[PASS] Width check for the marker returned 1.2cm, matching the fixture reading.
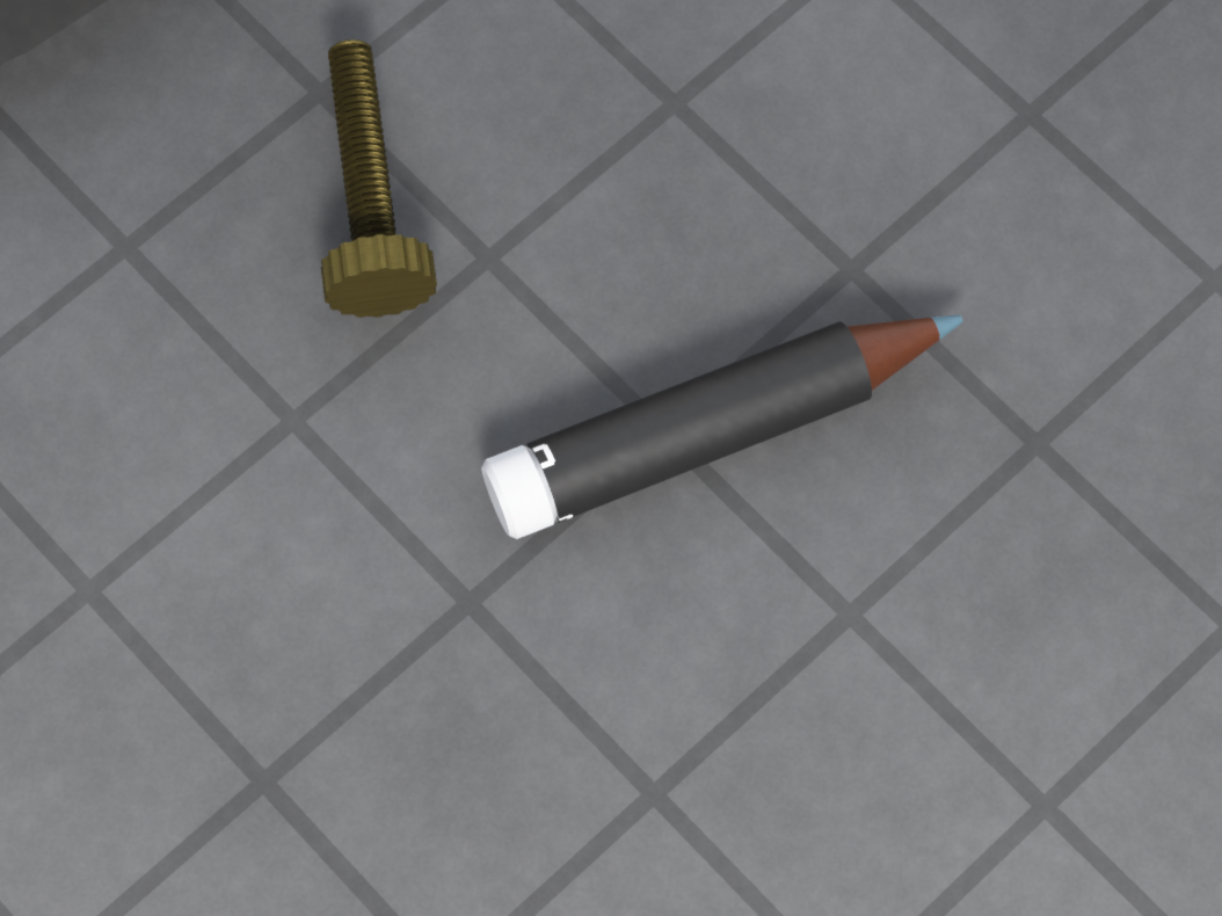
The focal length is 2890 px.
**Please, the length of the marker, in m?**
0.074 meters.

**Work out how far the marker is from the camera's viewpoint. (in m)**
The camera is 0.412 meters from the marker.

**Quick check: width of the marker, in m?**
0.012 meters

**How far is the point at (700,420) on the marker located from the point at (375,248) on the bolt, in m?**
Straight line: 0.053 meters.

